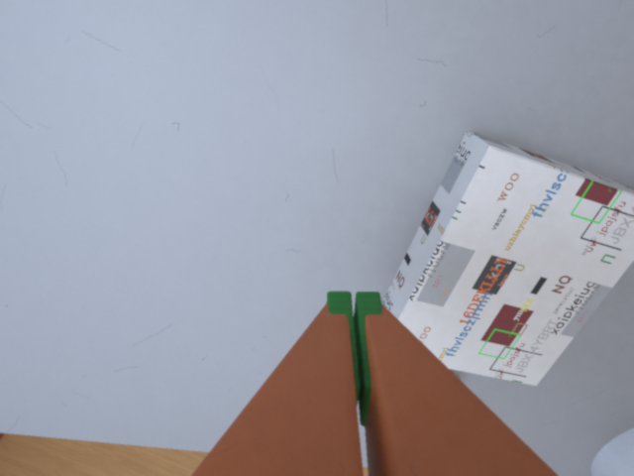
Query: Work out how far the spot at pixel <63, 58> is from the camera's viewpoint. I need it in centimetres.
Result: roughly 15.9 cm
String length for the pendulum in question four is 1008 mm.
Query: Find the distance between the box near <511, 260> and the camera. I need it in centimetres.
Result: roughly 19.1 cm
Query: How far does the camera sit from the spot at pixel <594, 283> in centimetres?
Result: roughly 20.1 cm
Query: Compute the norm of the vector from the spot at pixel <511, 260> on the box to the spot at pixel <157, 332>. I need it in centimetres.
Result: roughly 17.5 cm
